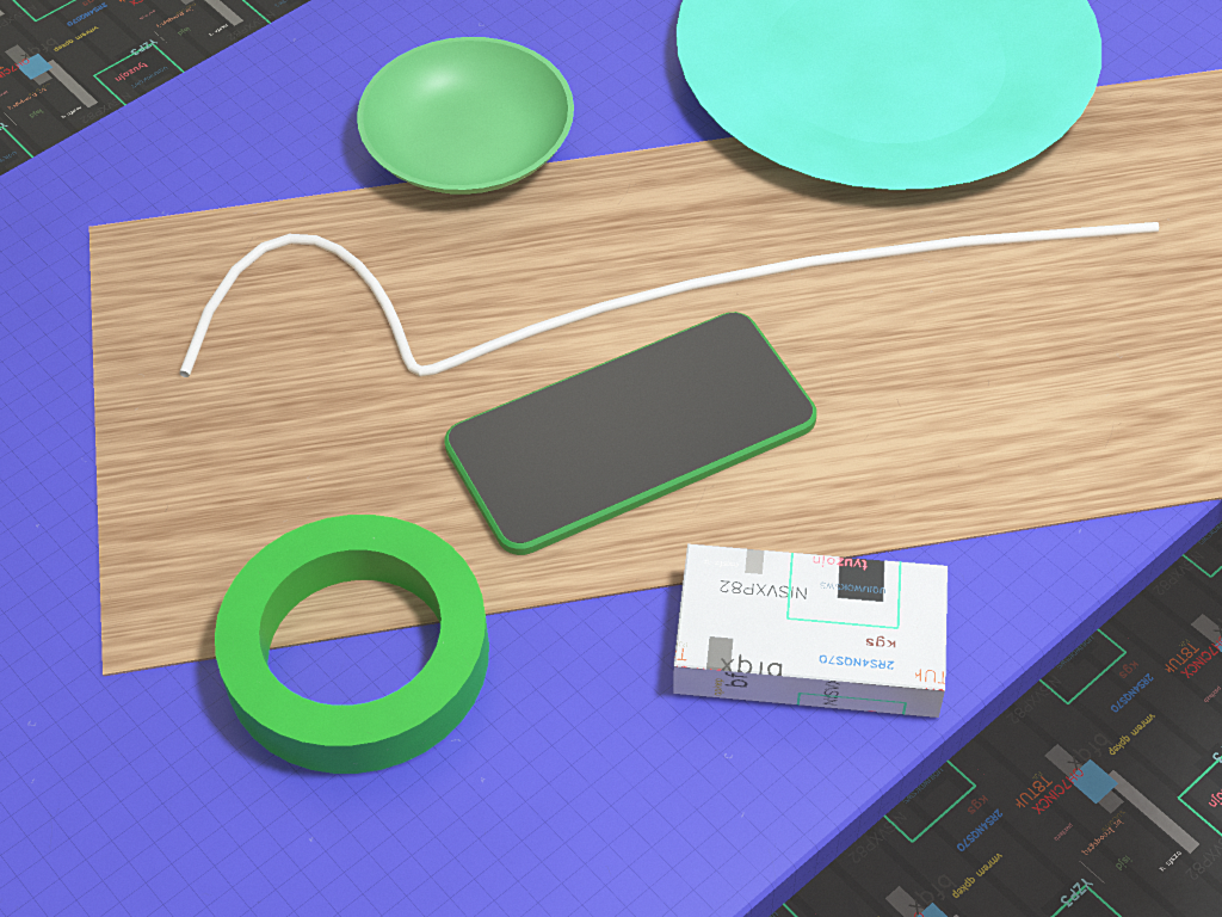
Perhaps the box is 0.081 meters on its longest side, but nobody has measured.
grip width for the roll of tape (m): 0.111
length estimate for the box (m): 0.11
